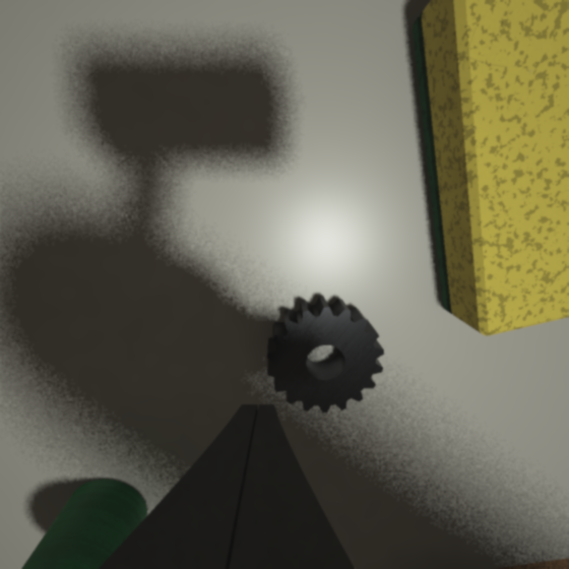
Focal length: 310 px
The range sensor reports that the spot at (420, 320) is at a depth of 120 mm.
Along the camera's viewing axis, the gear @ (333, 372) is 115 mm out.
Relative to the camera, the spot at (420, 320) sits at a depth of 120 mm.
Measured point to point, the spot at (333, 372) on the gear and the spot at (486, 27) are 107 mm apart.
